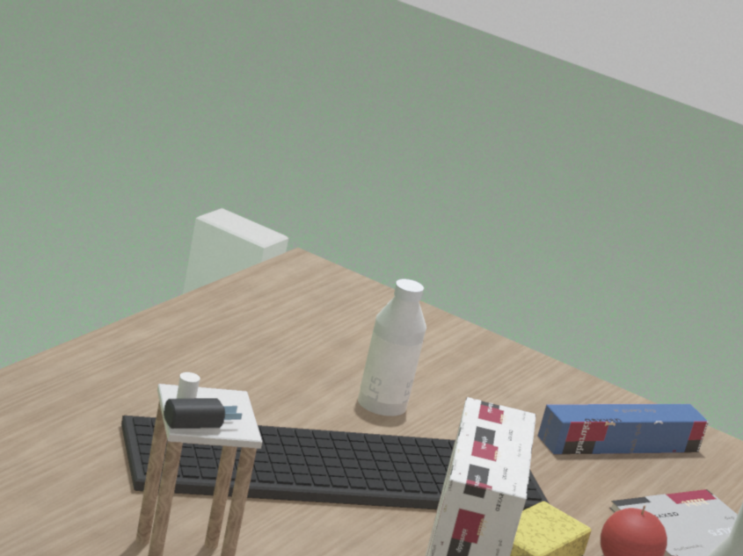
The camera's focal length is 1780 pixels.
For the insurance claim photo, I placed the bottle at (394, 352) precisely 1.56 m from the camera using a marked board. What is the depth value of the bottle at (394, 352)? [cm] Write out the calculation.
Distance from the camera ≈ 156.0 cm (as stated)
There's nothing to calculate: the depth is 156.0 cm.
